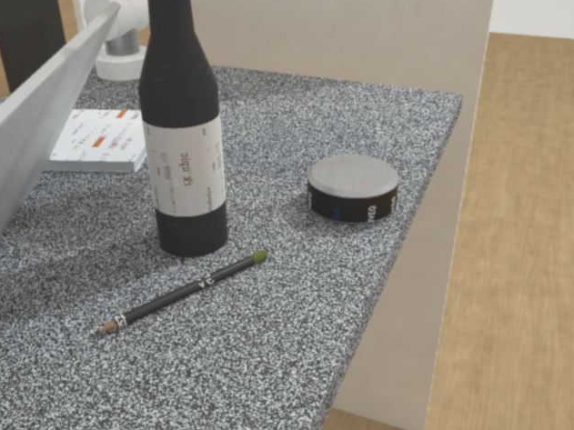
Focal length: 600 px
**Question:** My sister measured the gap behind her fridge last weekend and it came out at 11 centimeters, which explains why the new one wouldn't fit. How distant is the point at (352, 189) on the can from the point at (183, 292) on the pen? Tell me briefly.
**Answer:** Around 17.5 centimeters, point to point.

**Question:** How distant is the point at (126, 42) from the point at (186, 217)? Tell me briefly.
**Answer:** About 50.7 centimeters.

